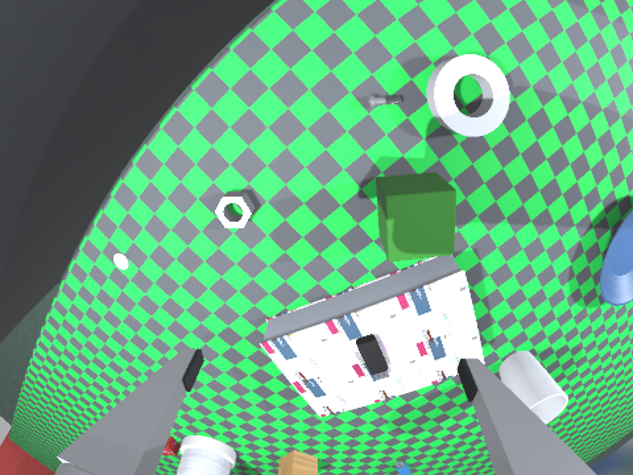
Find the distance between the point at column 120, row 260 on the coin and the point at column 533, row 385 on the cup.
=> 44.3 centimetres
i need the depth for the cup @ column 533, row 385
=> 27.5 centimetres
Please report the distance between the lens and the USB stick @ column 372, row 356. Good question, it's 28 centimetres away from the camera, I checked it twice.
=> 28 centimetres
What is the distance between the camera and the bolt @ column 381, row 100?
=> 22.5 centimetres
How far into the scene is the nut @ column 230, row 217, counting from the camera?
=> 27 centimetres
